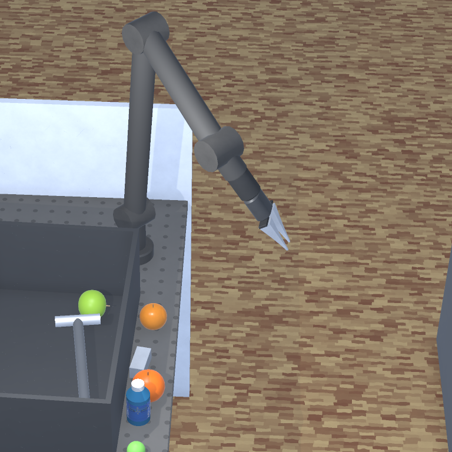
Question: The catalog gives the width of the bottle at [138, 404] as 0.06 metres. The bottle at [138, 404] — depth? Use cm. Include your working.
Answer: Actual span = 6.0 cm (from the question)
Edges: (126, 402), (149, 402)
Span in pixels = 149 - 126 = 23 px
Focal length ≈ 1480 px
Distance = focal length × actual span / span in pixels = 1480 × 6.0 / 23 = 386.1 cm
